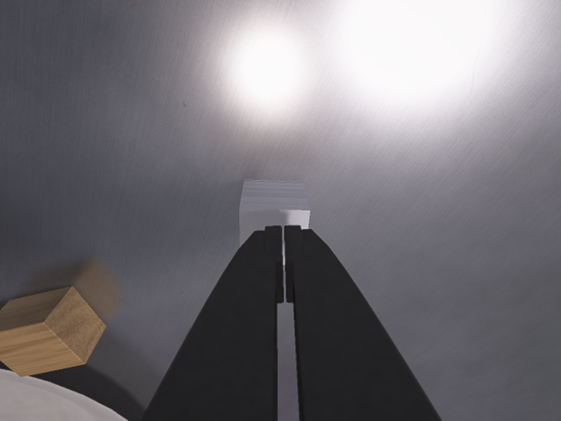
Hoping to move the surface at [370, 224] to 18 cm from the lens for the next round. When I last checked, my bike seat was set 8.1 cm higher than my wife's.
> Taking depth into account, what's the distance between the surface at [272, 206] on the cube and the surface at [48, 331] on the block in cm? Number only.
14.7
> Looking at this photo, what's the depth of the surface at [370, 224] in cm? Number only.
17
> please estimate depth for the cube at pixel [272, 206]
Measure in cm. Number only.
13
